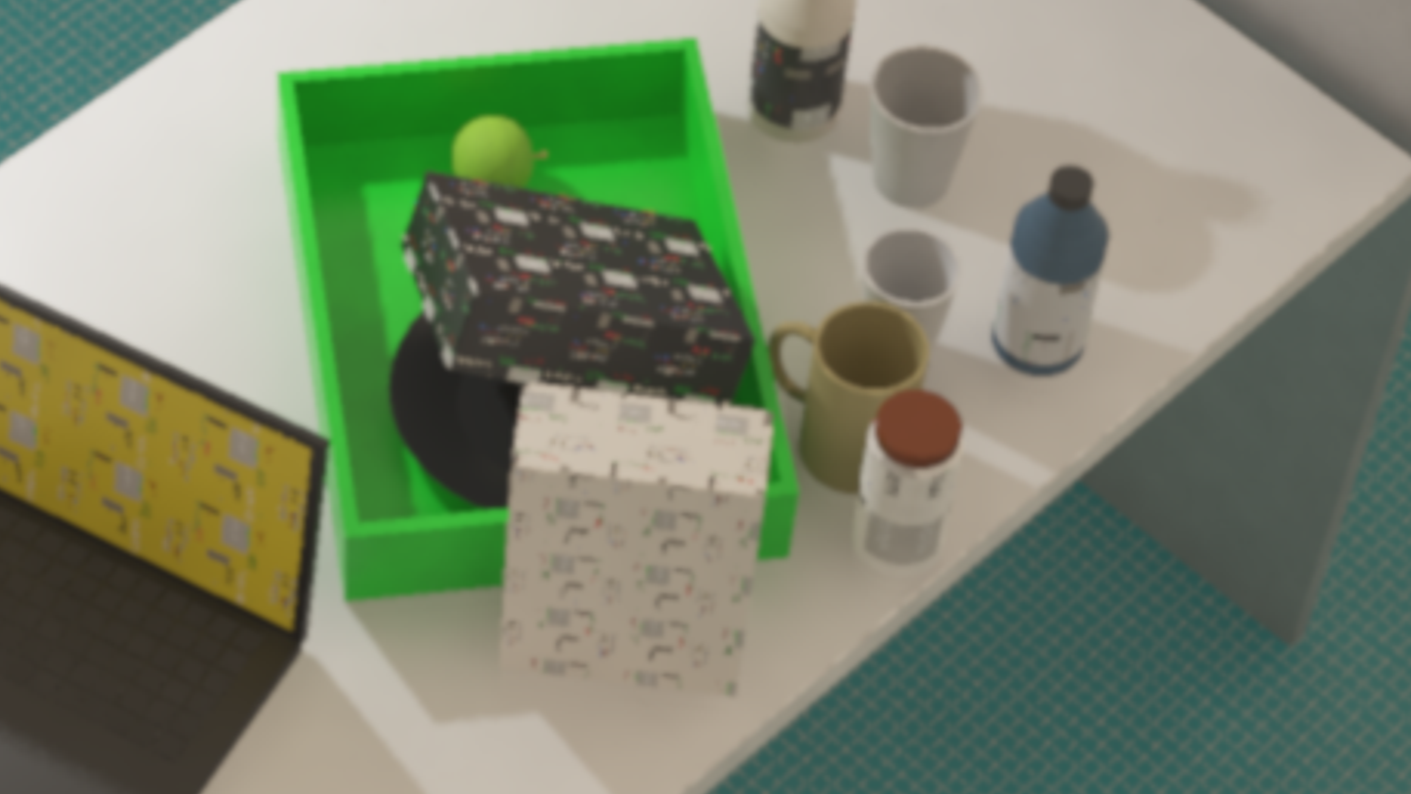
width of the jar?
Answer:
0.06 m, roughly.
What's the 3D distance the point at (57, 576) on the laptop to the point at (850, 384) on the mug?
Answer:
Approximately 0.55 m.
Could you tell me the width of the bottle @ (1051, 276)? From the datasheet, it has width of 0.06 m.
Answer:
You said it's 0.06 m.
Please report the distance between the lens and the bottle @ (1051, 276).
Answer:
That's 2.94 m.
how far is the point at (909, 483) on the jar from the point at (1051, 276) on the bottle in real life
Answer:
It comes to 0.2 m.
